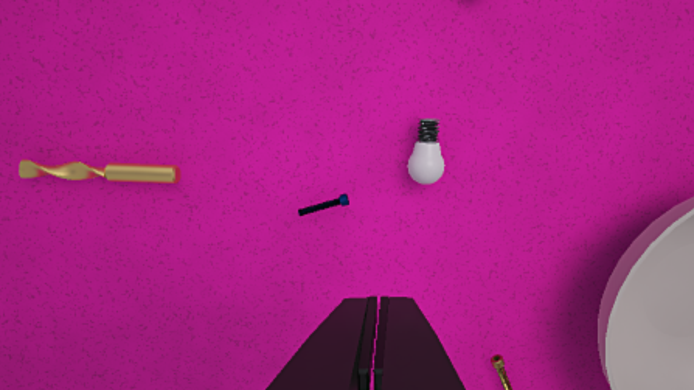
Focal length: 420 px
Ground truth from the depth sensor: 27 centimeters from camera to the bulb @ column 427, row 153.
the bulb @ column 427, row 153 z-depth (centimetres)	27
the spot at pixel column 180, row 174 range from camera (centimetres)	30.1
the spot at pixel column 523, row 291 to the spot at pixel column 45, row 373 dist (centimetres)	36.9
